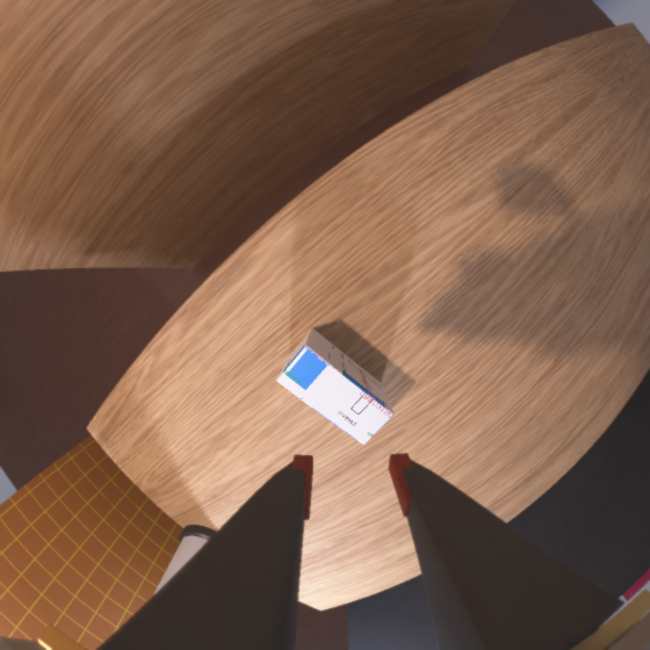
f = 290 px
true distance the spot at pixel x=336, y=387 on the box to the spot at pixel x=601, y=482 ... 22 inches
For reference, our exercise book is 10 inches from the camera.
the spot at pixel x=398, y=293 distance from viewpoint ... 11 inches
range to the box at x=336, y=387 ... 8 inches
